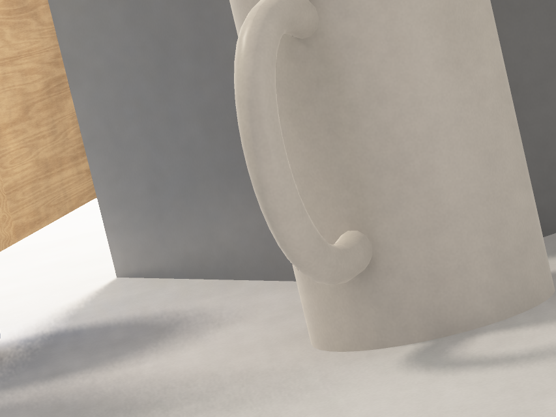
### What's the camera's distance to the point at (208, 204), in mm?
Close to 695 mm.

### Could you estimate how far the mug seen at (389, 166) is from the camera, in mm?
Its depth is about 502 mm.

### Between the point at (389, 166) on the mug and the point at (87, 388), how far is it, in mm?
roughly 113 mm

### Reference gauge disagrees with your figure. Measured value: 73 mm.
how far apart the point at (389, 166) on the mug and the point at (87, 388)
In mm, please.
73 mm

